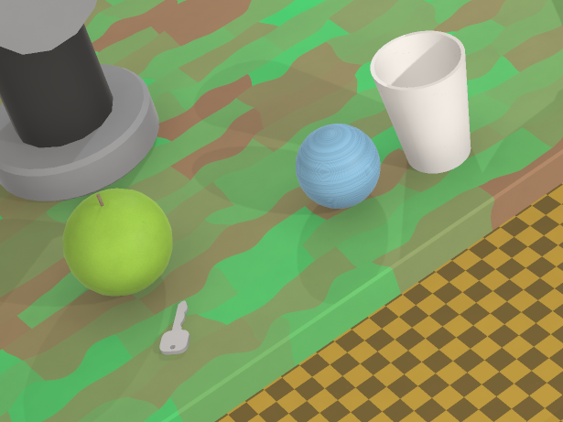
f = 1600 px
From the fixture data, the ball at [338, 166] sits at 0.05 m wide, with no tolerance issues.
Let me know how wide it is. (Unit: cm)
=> 5 centimeters
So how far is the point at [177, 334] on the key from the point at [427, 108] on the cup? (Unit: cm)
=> 19.6 centimeters
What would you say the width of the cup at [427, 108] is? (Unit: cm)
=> 4.9 centimeters
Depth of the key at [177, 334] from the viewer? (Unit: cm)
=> 92 centimeters
